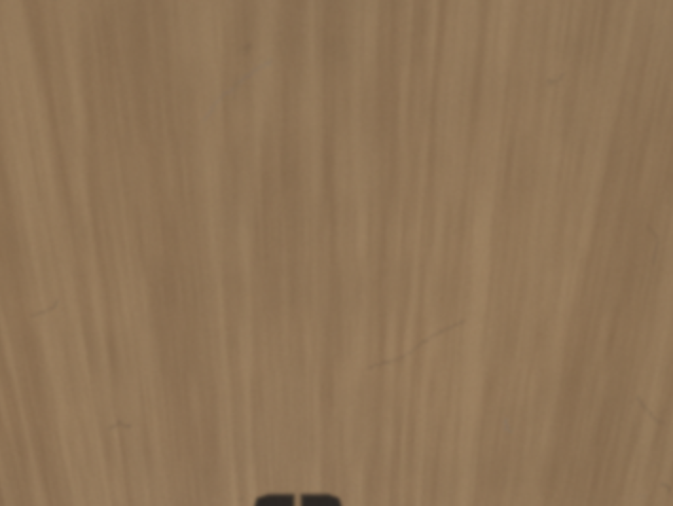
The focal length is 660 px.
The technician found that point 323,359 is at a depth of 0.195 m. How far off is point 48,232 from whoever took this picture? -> 0.174 m.
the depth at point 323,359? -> No need to estimate: it's 0.195 m.
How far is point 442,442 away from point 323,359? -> 0.049 m
